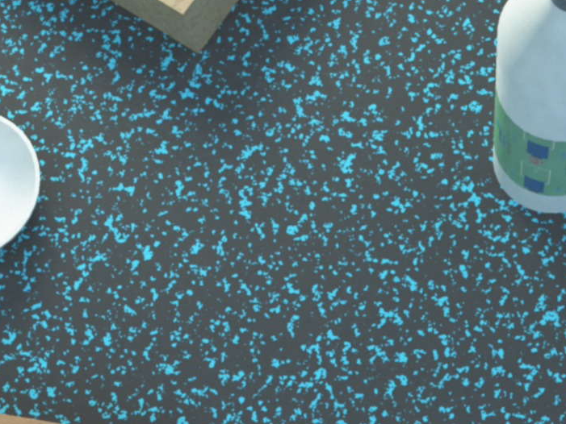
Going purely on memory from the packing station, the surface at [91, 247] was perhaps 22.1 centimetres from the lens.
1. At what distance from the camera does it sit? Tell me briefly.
Estimated at 126.4 centimetres.
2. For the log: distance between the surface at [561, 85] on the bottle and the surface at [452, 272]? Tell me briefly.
Straight line: 25.7 centimetres.
